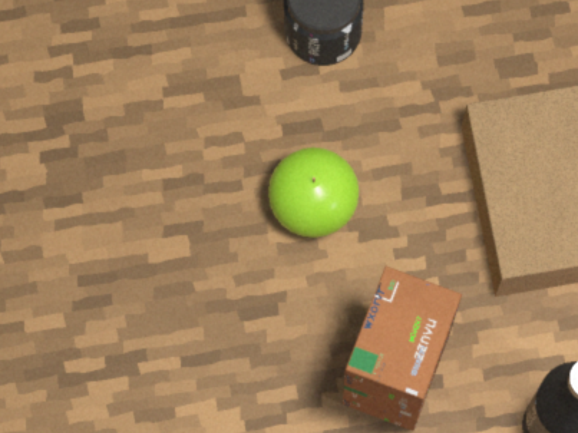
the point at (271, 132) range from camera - 6.3 feet
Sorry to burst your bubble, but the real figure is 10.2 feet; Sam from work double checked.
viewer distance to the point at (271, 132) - 10.2 feet
